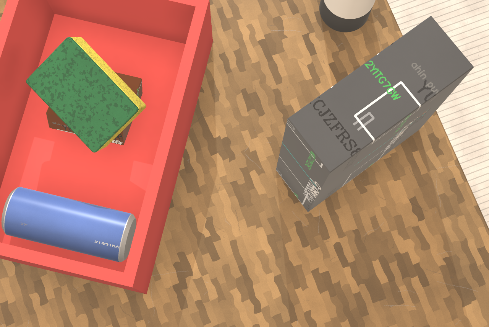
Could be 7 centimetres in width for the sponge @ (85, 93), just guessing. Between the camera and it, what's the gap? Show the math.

True size ≈ 7.3 cm
Edge pixels: (60, 117), (111, 68)
Size in the image = sqrt((111 - 60)^2 + (117 - 68)^2) = 71 px
Focal length ≈ 790 px
Distance from the camera = focal length * true size / size in the image = 790 * 7.3 / 71 = 81.2 cm
